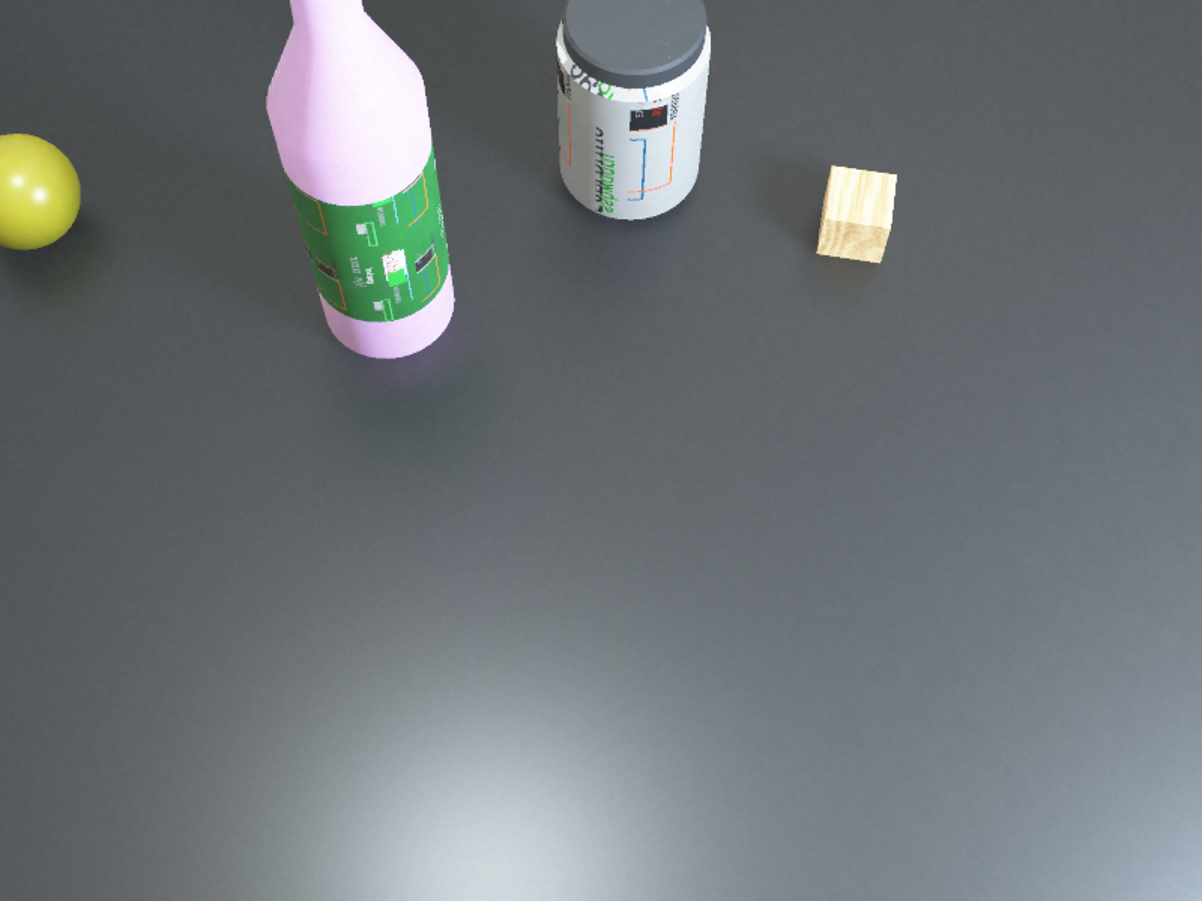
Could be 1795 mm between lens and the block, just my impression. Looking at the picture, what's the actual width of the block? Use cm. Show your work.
Distance from the camera ≈ 91.0 cm
Edges: (822, 209), (889, 219)
Size in pixels = √((889 - 822)² + (219 - 209)²) = 68 px
Focal length ≈ 1580 px
Physical size = distance from the camera × size in pixels / focal length = 91.0 × 68 / 1580 = 3.9 cm
